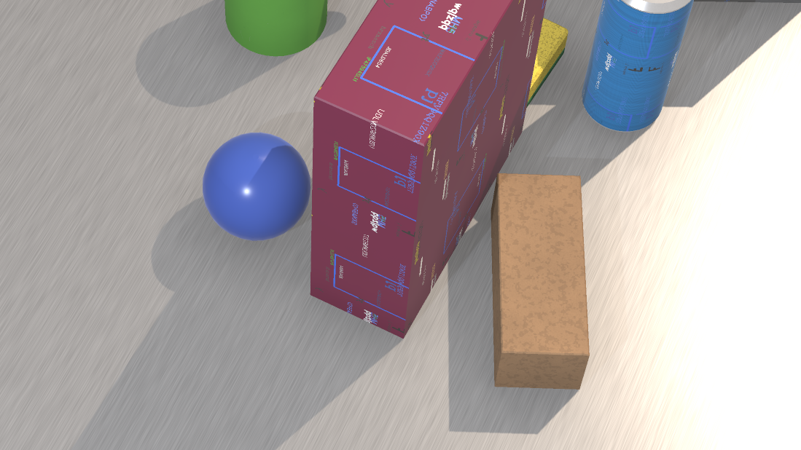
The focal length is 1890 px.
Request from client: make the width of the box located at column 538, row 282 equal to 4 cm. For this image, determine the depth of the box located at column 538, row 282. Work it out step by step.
Actual size ≈ 5.5 cm
Edges: (492, 282), (585, 280)
Size in pixels = √((585 - 492)² + (282 - 280)²) = 93 px
Depth = focal length × actual size / size in pixels = 1890 × 5.5 / 93 = 111.8 cm
